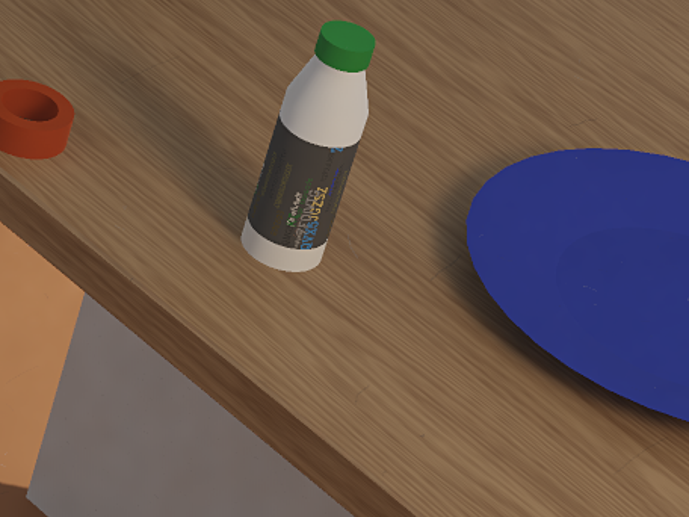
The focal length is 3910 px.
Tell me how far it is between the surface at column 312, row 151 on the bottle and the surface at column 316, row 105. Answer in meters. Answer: 0.03 m.
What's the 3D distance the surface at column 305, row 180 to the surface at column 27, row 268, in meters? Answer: 1.62 m.
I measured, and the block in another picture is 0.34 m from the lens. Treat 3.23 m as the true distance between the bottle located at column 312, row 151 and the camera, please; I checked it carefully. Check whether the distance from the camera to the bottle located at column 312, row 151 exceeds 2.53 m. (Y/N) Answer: Y.
